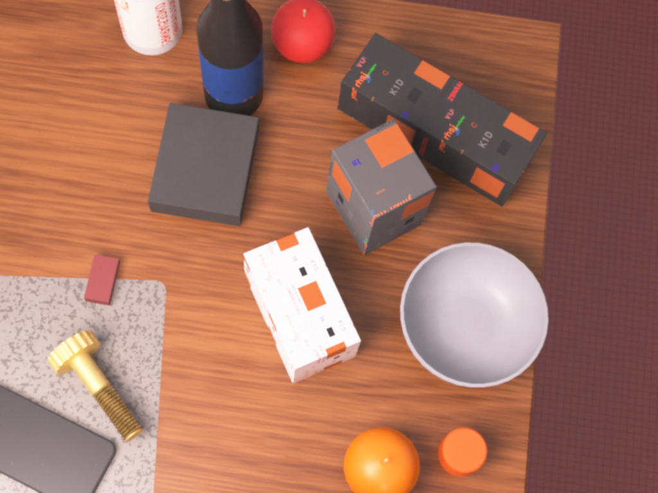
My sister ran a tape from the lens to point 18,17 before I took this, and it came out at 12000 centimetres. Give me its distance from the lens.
I think there's been a mix-up: it looks like 117.3 centimetres, not 12000 centimetres.

